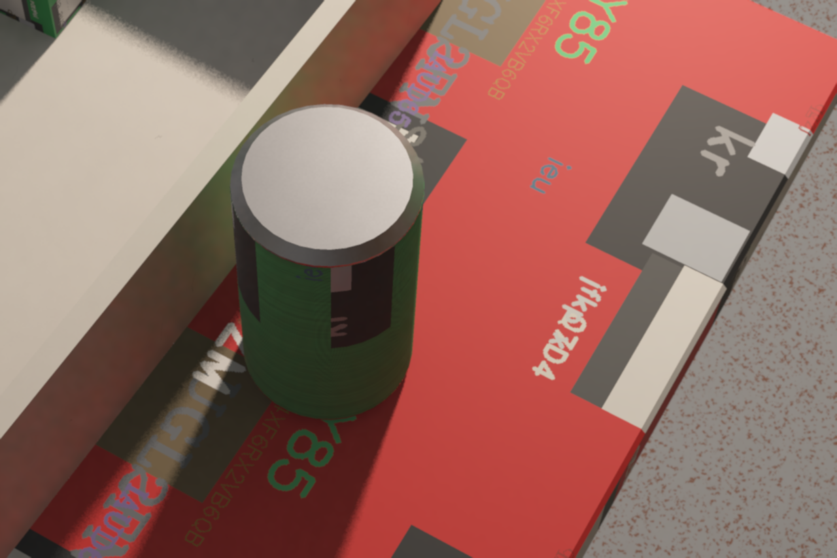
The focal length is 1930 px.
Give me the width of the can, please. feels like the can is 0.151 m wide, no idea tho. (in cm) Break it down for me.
Distance from the camera ≈ 67.6 cm
Edges: (236, 262), (418, 262)
Apparent size = 418 - 236 = 182 px
Actual size = distance from the camera × apparent size / focal length = 67.6 × 182 / 1930 = 6.4 cm
